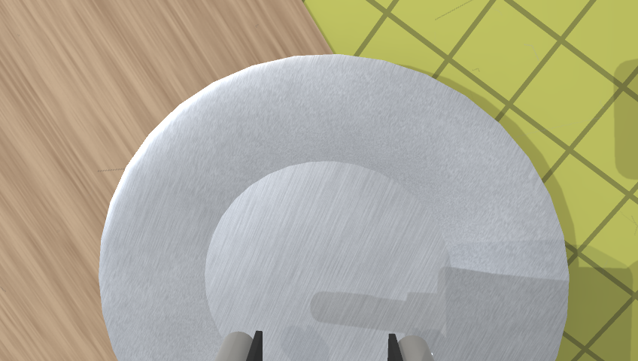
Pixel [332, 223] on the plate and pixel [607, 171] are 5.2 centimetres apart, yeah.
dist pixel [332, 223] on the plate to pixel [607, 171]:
5.2 centimetres.
